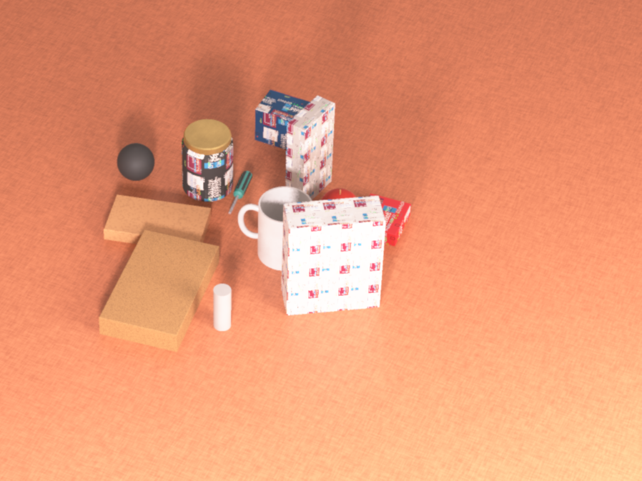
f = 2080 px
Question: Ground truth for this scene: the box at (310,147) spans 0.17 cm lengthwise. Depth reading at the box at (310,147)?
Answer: Around 3.56 m

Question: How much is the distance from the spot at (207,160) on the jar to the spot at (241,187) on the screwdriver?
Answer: Around 0.1 m

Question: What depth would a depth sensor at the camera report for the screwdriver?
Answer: Around 3.64 m

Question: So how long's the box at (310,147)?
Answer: I think there's been a mix-up: it looks like 0.17 m, not 0.17 cm.

